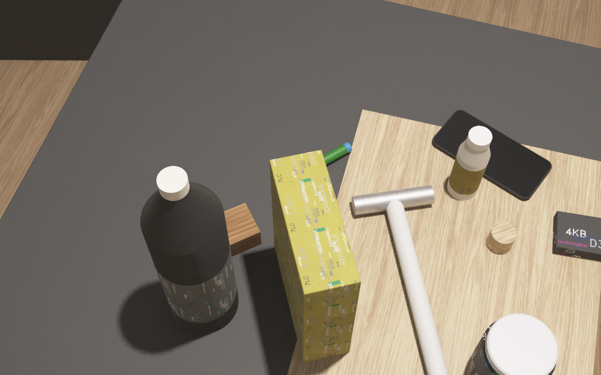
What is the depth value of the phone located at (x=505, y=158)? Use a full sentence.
The depth of the phone located at (x=505, y=158) is 1.139 meters.
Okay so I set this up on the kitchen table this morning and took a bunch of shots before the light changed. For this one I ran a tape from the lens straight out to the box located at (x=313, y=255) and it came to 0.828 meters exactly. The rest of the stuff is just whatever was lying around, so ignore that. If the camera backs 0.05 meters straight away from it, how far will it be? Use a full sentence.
That comes to 0.878 meters.
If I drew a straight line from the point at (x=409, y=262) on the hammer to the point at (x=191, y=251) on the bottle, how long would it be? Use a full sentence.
The straight-line distance between the point at (x=409, y=262) on the hammer and the point at (x=191, y=251) on the bottle is 0.338 meters.
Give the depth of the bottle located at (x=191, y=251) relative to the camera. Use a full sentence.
The bottle located at (x=191, y=251) is at a depth of 0.816 meters.
